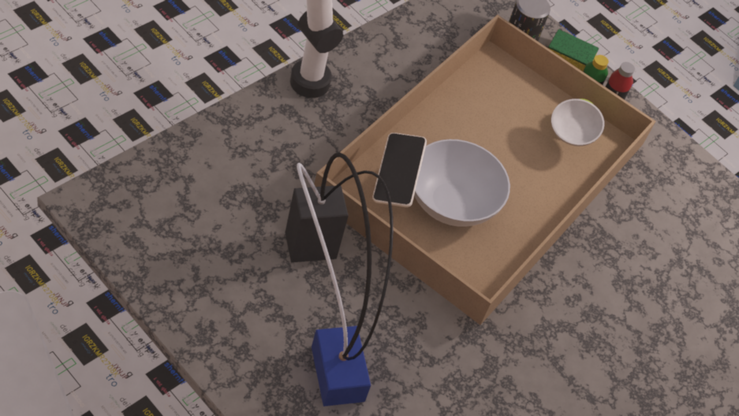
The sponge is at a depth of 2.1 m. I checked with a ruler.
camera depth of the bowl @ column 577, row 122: 2 m
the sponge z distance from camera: 2.1 m
